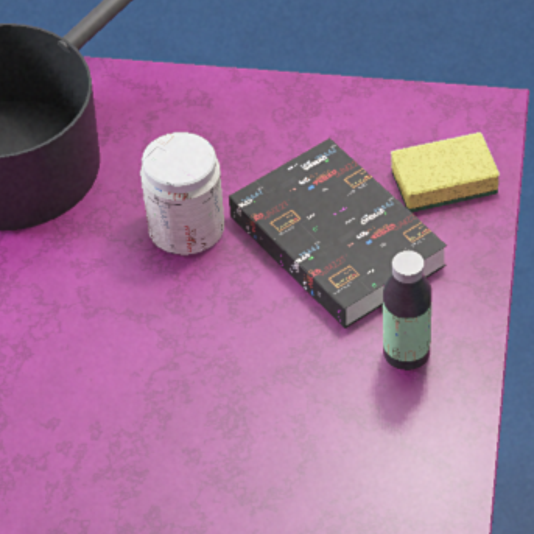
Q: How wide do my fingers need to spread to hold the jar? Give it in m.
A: approximately 0.08 m
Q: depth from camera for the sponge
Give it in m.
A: approximately 2.28 m
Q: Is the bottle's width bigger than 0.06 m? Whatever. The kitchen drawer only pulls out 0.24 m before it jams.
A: no
